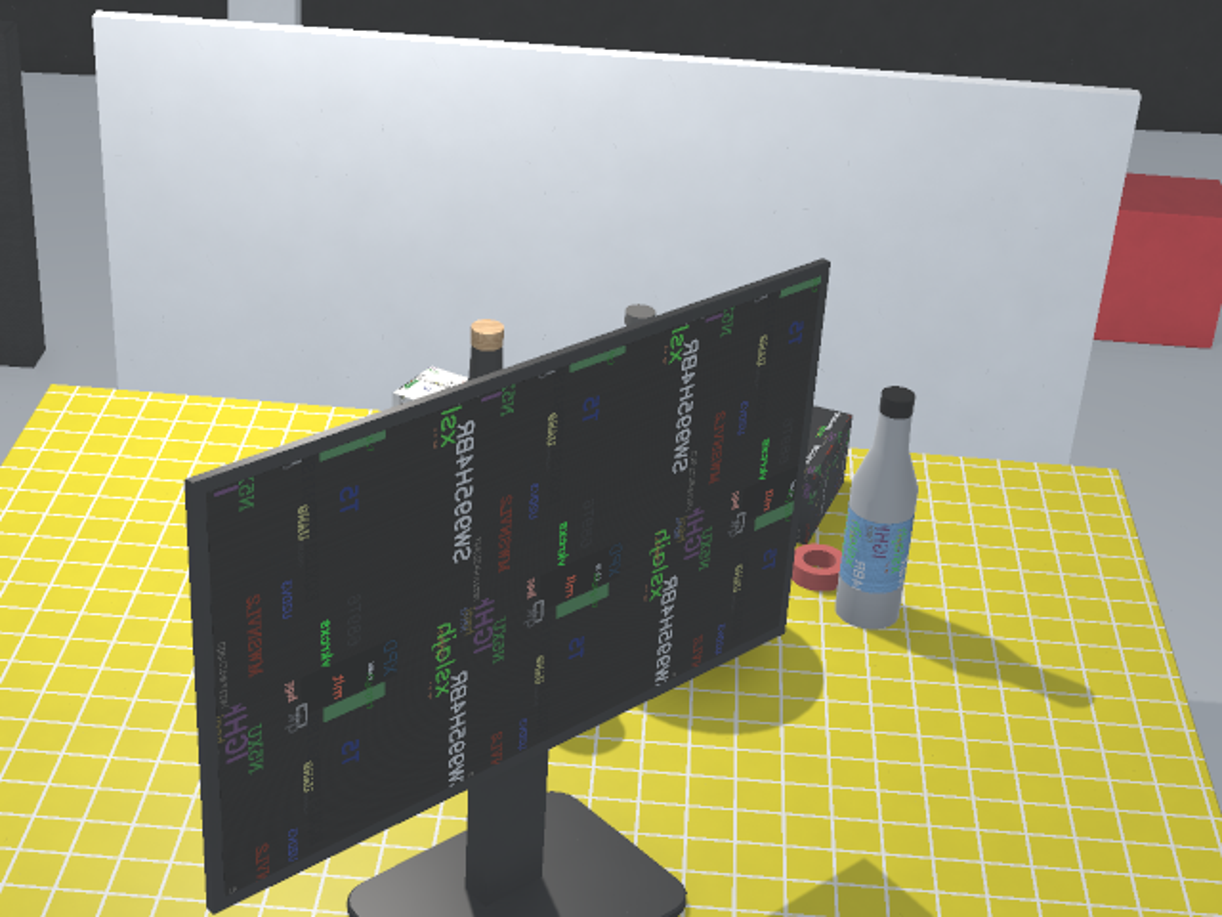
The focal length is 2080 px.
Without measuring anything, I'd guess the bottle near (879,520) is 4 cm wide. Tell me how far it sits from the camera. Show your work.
Actual span: about 5.6 cm
Edge pixels: (850, 502), (913, 512)
Span in pixels = sqrt((913 - 850)^2 + (512 - 502)^2) = 64 px
Depth = focal length * actual span / span in pixels = 2080 * 5.6 / 64 = 182.0 cm
